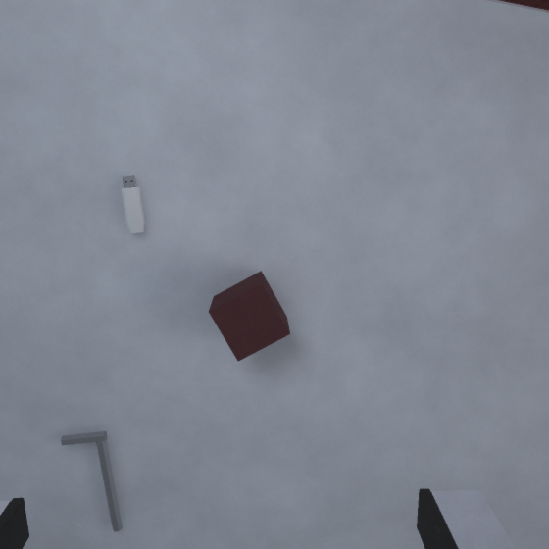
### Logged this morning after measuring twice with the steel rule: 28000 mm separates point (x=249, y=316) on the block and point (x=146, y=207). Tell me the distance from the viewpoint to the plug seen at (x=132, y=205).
332 mm

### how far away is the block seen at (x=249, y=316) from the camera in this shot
317 mm

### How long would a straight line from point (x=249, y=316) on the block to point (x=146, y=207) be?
Roughly 100 mm. The 28000 mm figure must have the wrong number or unit.

